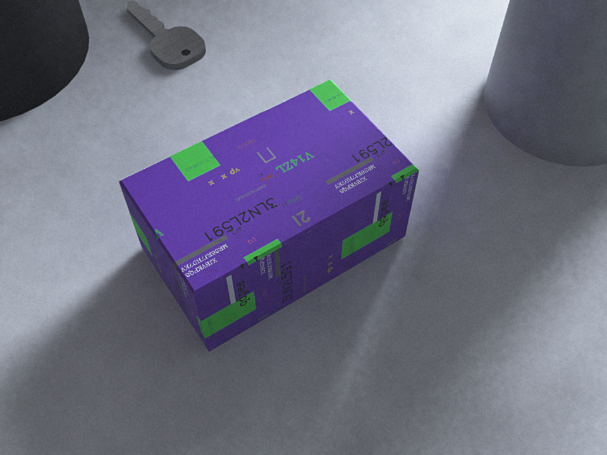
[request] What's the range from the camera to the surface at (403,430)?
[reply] 21.5 cm
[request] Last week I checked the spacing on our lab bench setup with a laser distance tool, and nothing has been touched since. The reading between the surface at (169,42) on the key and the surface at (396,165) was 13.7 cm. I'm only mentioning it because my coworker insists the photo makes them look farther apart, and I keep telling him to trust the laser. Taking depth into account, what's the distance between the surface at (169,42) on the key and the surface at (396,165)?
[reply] 13.7 cm
